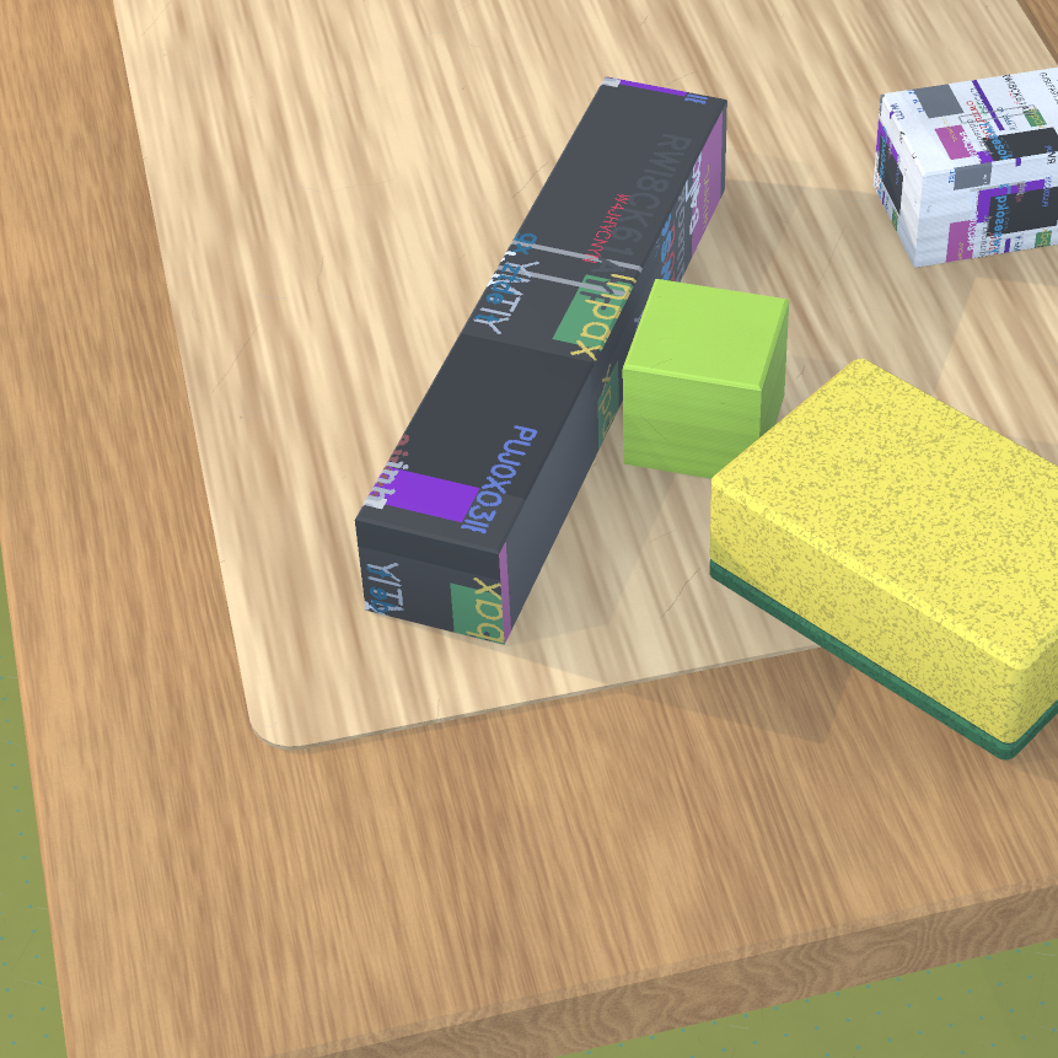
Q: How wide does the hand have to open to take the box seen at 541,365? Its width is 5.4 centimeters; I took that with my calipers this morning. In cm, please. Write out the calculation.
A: Real size ~ 5.4 cm (given)
No estimate is needed, so the answer is 5.4 cm.
